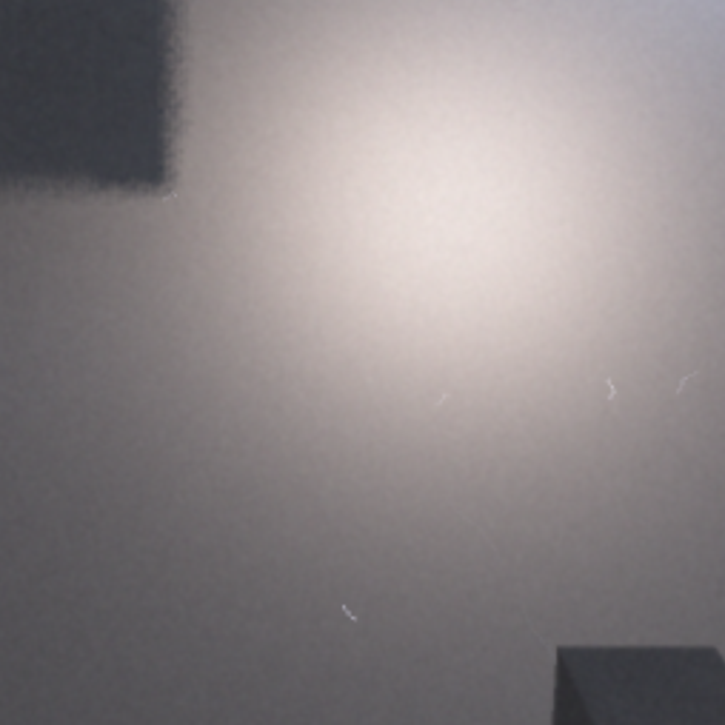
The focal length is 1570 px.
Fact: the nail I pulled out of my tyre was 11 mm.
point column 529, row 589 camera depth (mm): 247
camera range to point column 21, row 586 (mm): 234
